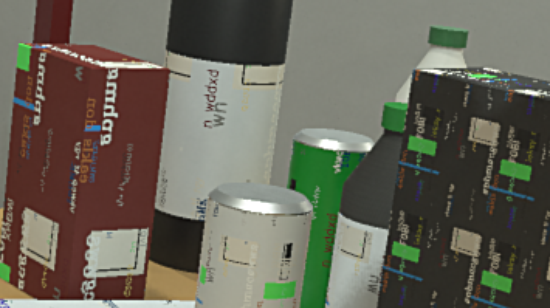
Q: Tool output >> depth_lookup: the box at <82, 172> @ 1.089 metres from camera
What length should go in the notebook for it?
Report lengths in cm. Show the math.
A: Depth: about 108.9 cm (your figure)
Edge pixels: (72, 299), (95, 45)
Size in the image = sqrt((95 - 72)^2 + (299 - 45)^2) = 255 px
Focal length: about 1530 px
Physical size = depth * size in the image / focal length = 108.9 * 255 / 1530 = 18.1 cm
